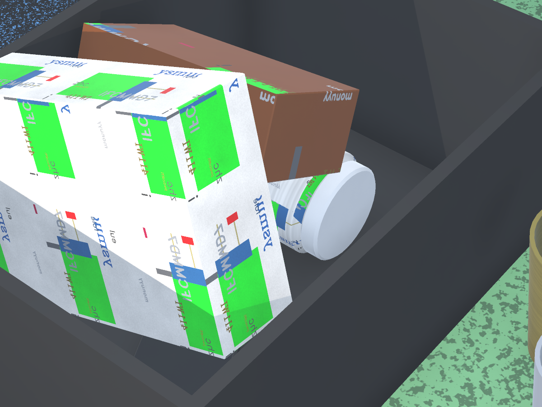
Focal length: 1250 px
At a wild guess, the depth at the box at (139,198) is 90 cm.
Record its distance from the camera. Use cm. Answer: 69.6 cm
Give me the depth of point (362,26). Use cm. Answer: 95.4 cm
